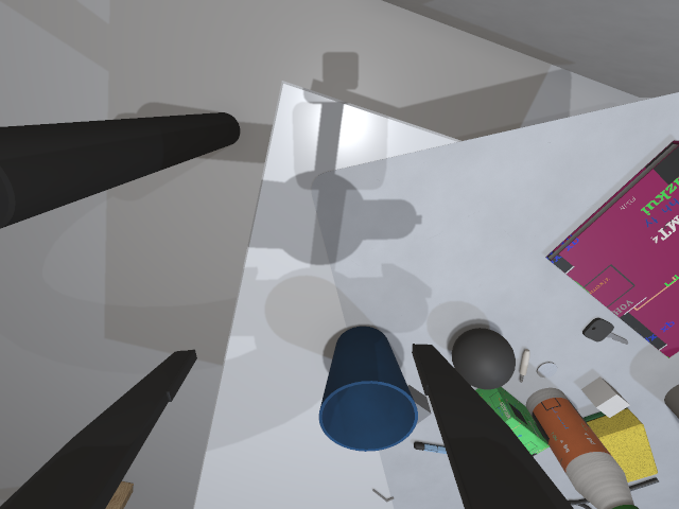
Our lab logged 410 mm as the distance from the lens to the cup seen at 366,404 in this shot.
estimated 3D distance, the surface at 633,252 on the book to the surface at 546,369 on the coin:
184 mm
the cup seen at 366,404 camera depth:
410 mm
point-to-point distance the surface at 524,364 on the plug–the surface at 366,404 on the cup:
219 mm
